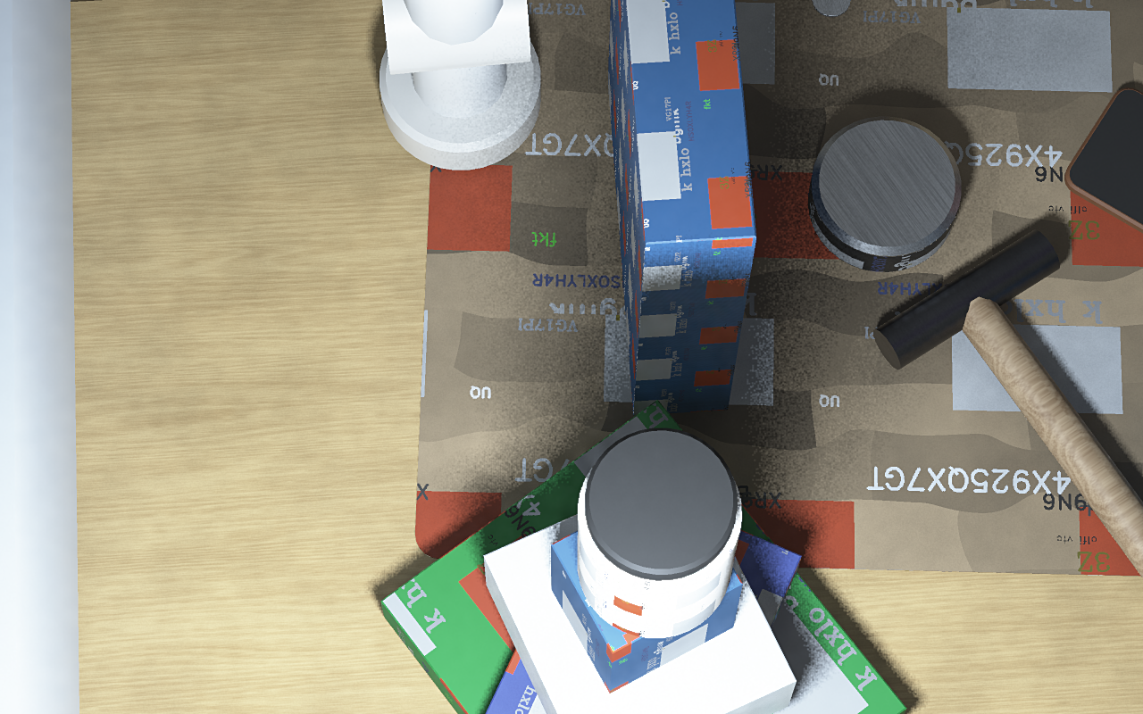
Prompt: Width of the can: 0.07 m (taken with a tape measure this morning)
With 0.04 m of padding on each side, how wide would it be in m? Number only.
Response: 0.15

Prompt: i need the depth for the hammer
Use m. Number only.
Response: 1.45

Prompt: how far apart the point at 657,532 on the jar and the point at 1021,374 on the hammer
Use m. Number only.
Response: 0.34

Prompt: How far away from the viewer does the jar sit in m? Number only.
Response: 1.16

